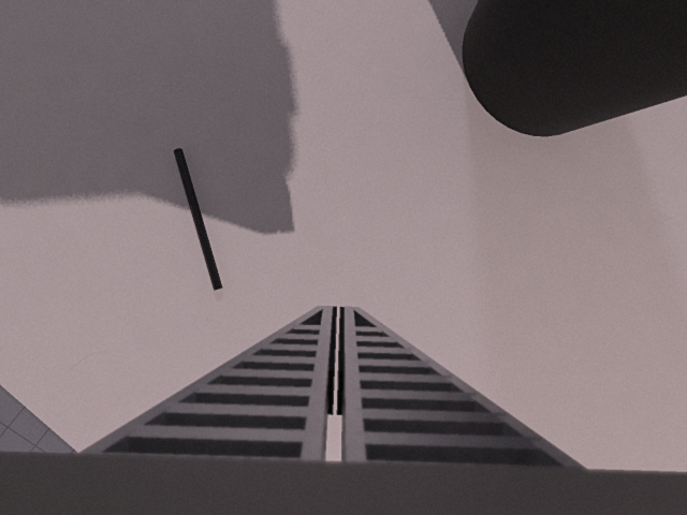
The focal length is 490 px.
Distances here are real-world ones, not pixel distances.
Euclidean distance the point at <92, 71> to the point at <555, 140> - 17 cm.
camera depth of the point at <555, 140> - 19 cm.
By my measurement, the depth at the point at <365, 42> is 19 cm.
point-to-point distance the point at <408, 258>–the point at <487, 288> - 3 cm.
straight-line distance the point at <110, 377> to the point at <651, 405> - 20 cm.
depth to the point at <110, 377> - 16 cm.
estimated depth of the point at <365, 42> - 19 cm.
